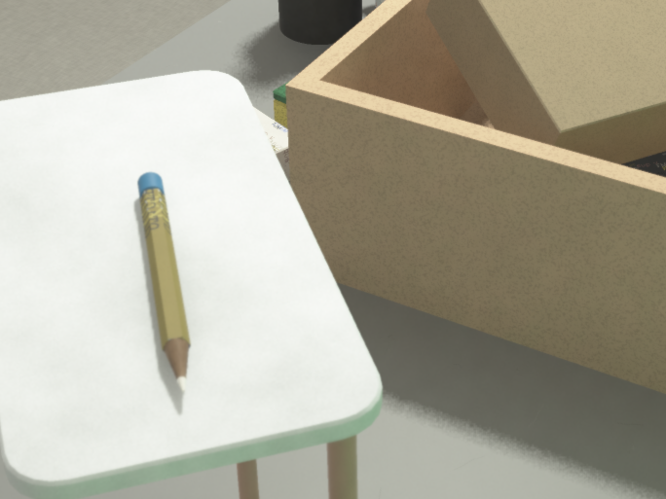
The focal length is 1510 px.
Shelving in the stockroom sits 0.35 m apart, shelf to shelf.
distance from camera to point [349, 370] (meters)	0.444
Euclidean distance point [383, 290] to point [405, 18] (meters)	0.158
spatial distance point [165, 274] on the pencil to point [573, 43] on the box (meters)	0.368
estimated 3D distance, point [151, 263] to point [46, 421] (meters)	0.07
